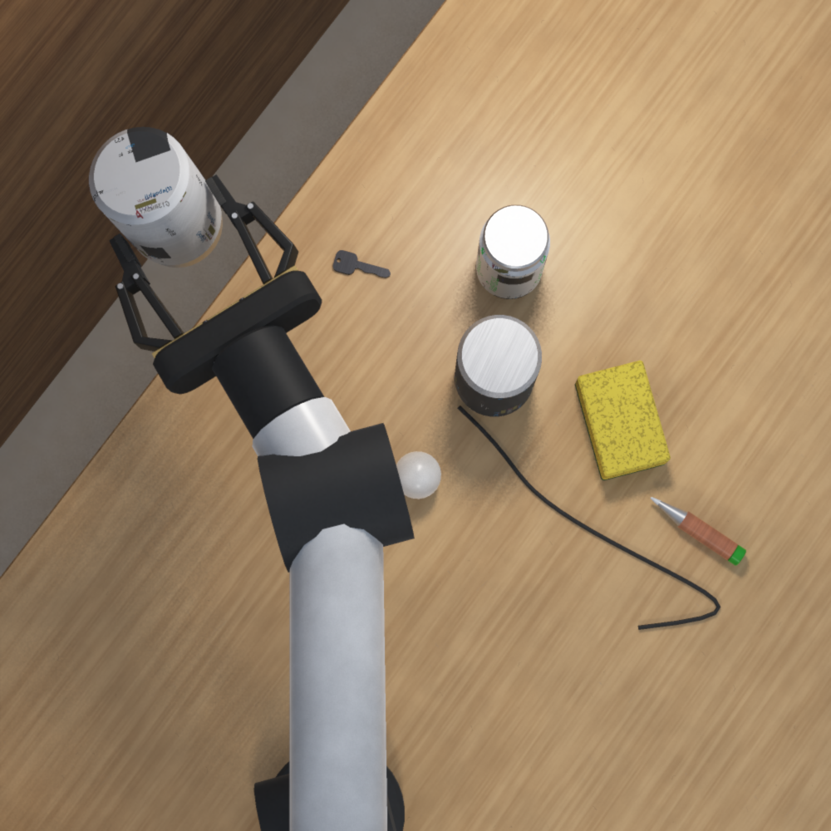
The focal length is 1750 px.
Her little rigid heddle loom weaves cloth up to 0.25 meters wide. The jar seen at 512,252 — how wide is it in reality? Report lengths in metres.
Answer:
0.06
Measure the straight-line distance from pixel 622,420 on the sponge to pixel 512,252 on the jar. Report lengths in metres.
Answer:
0.19
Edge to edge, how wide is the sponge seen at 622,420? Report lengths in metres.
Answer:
0.07
